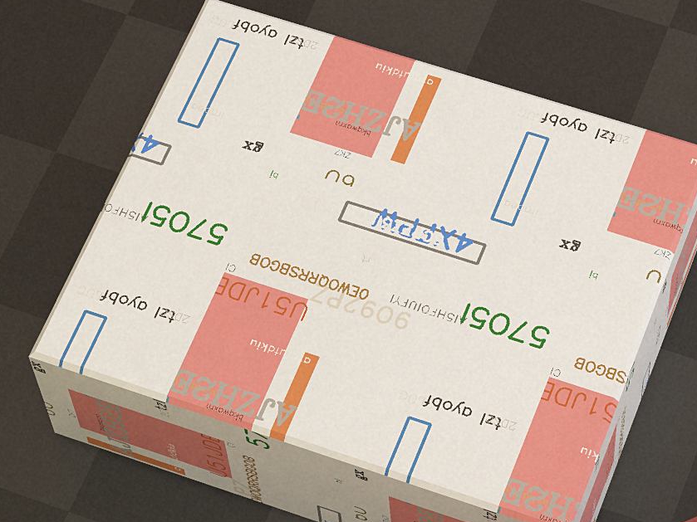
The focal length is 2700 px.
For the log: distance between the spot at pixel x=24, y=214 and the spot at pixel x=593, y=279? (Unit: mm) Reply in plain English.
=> Roughly 100 millimeters in a straight line.
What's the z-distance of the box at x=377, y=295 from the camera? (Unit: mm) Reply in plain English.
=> Close to 402 millimeters.
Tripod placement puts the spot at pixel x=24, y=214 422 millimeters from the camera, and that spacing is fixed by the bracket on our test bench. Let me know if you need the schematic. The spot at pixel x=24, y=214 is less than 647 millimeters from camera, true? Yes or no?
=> yes
